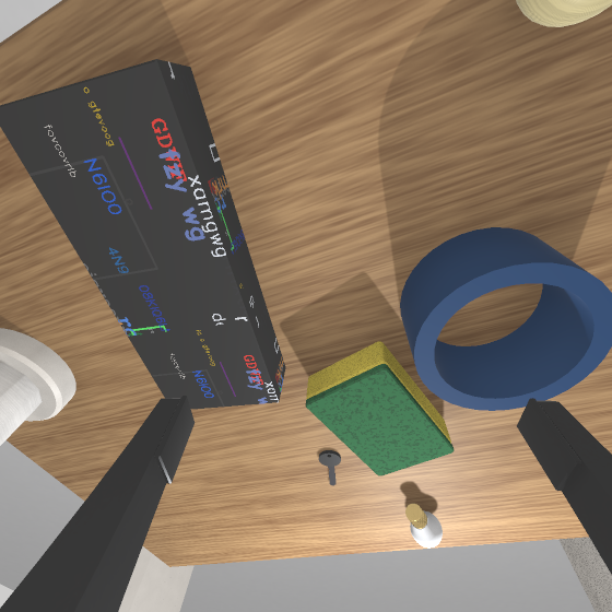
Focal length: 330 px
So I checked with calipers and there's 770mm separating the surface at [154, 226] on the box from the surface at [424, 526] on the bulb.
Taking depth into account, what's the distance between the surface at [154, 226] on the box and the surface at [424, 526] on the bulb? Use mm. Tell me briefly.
770mm, as you mentioned.
